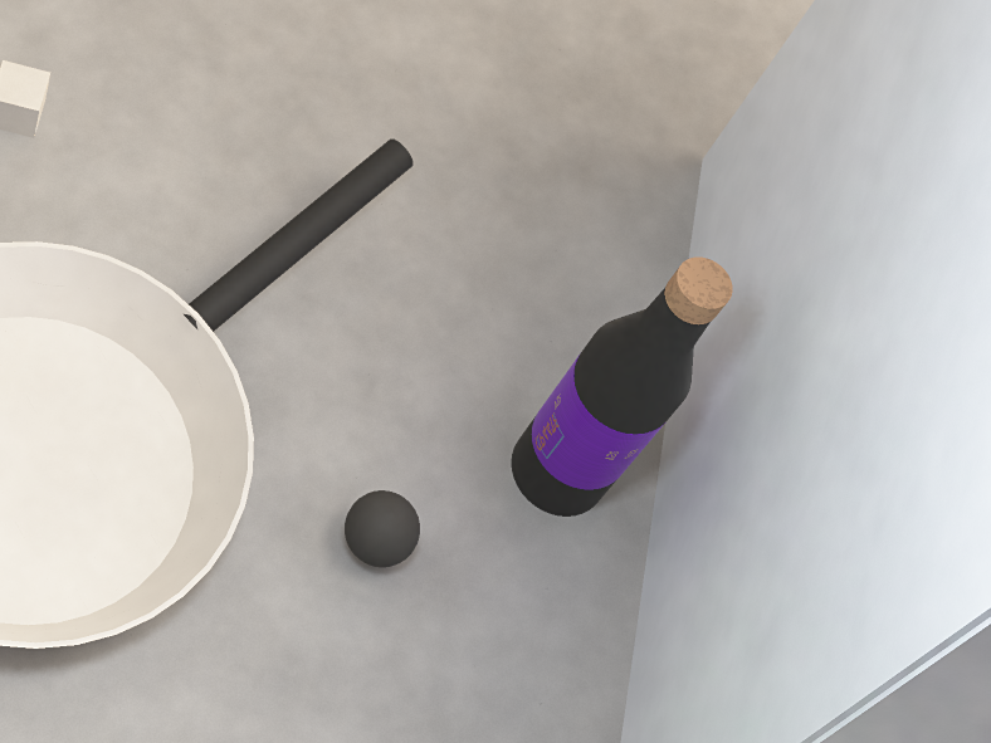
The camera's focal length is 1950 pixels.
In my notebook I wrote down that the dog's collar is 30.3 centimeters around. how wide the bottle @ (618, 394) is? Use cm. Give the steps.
Distance ~ 105.7 cm
Edges: (583, 350), (668, 418)
Apparent size = sqrt((668 - 583)**2 + (418 - 350)**2) = 109 px
True size = distance * apparent size / focal length = 105.7 * 109 / 1950 = 5.9 cm
